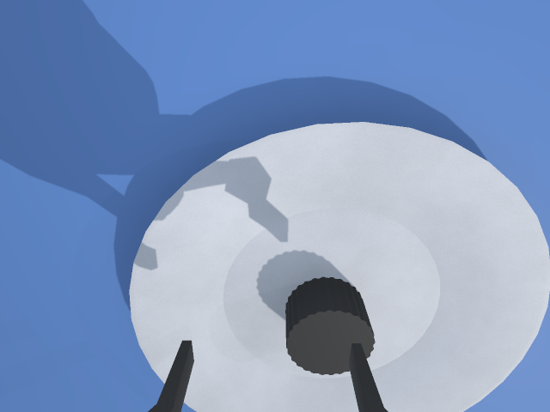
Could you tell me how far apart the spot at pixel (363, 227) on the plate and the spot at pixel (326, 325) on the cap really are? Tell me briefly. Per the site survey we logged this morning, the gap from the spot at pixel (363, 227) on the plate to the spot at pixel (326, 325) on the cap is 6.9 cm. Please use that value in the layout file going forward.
6.9 cm
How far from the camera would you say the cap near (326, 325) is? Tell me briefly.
The camera is 22.2 cm from the cap near (326, 325).
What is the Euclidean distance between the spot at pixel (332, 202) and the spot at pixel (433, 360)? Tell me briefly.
It comes to 16.4 cm.
